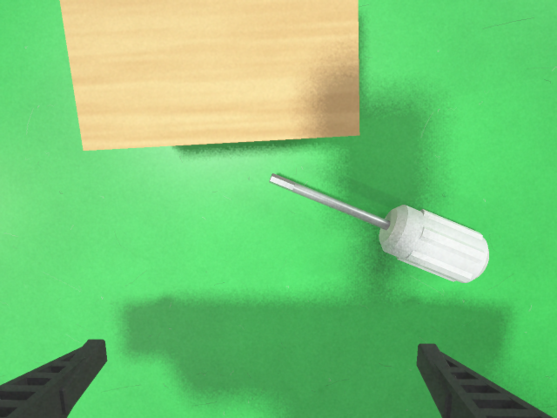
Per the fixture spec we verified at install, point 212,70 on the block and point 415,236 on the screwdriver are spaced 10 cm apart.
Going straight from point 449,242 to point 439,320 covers 5 cm.
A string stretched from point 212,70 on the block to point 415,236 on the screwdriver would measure 10 cm.
